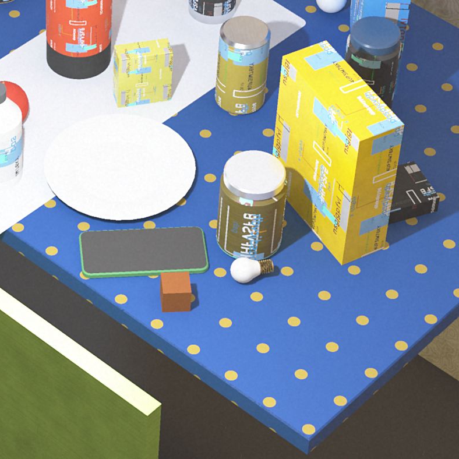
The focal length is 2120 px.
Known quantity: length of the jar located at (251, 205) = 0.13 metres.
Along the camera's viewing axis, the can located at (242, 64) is 2.67 metres out.
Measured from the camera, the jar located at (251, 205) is 2.49 metres away.
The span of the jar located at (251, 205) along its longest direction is 0.13 metres.
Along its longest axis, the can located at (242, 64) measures 0.13 metres.
